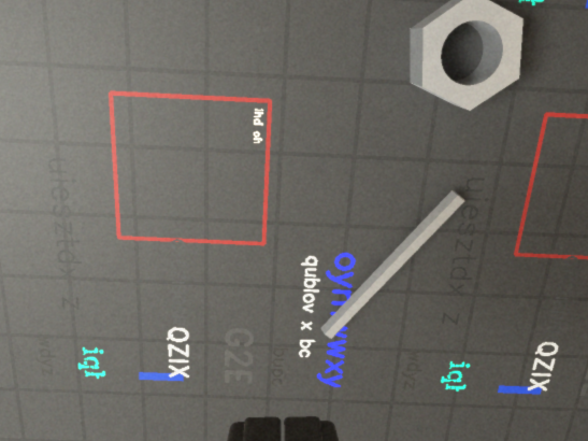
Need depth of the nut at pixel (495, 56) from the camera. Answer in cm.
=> 17.8 cm
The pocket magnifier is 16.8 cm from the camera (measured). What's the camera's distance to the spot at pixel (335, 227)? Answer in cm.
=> 20.9 cm
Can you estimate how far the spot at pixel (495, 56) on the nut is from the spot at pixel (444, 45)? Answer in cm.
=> 1.8 cm
